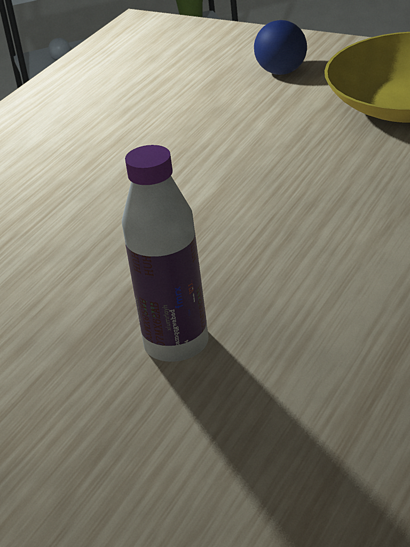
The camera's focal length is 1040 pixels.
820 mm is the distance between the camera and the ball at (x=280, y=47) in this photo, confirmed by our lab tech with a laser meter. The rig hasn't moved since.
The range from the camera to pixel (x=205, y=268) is 641 mm.
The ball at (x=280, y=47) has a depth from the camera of 820 mm.
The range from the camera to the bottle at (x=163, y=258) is 532 mm.
